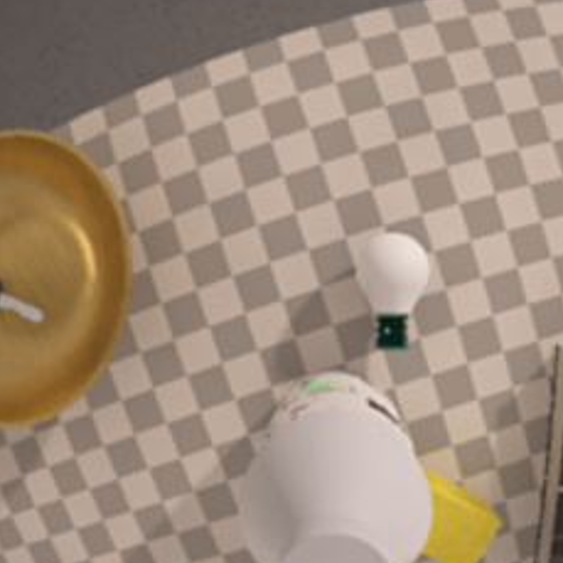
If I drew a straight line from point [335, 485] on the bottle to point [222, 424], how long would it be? Roughly 150 mm.
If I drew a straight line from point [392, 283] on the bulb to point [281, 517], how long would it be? Roughly 131 mm.
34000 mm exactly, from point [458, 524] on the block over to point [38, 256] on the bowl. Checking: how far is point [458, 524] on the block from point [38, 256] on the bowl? Roughly 257 mm. The 34000 mm figure must have the wrong number or unit.
